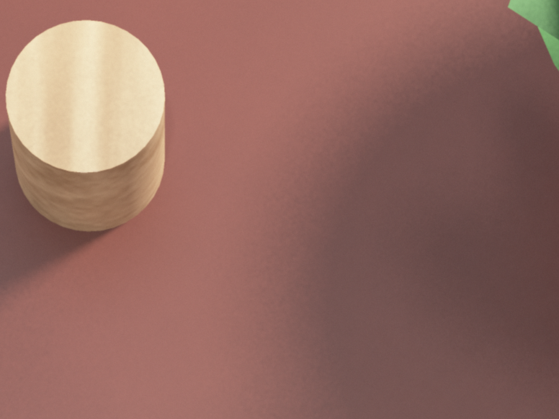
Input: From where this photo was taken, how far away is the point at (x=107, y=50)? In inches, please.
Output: 23 inches
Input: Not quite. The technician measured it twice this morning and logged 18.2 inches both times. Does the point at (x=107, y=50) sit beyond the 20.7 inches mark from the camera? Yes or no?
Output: no
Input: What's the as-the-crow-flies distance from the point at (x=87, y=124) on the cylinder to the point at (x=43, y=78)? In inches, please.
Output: 0.3 inches
